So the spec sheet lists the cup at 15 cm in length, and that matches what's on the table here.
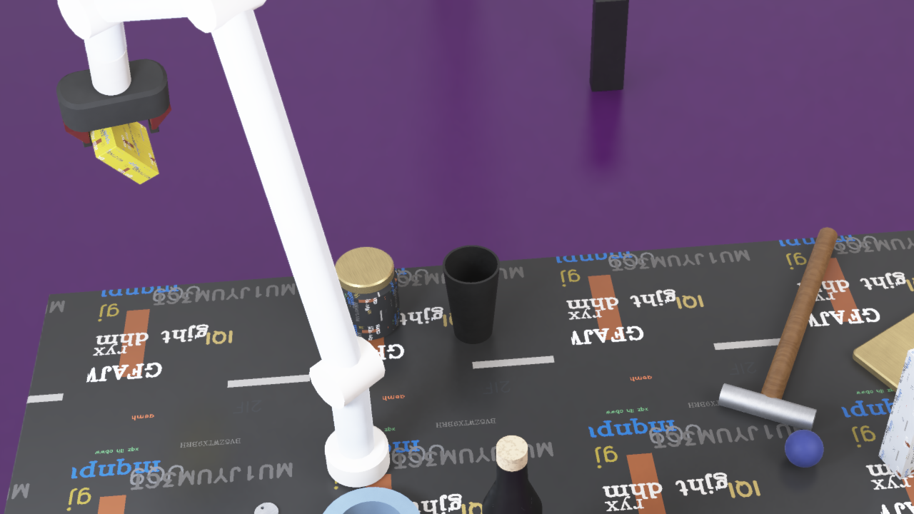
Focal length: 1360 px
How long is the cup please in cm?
15 cm
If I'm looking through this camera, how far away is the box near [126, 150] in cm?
about 186 cm
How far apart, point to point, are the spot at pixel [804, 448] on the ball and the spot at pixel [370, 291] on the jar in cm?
about 65 cm
